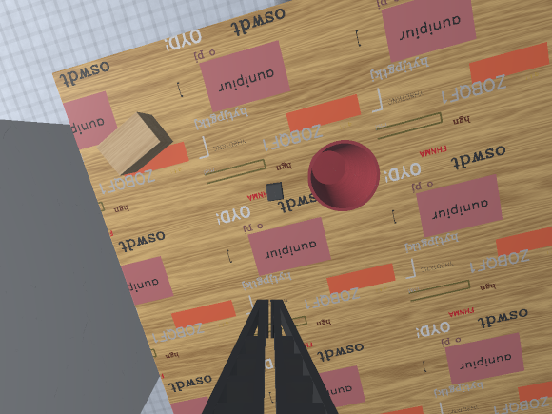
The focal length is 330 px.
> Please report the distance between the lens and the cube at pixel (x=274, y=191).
39.6 centimetres
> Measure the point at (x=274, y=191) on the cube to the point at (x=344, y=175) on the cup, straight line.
8.7 centimetres
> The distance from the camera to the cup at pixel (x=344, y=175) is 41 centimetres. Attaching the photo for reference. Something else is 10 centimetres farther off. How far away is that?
51 centimetres
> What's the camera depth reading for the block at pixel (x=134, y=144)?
36.8 centimetres
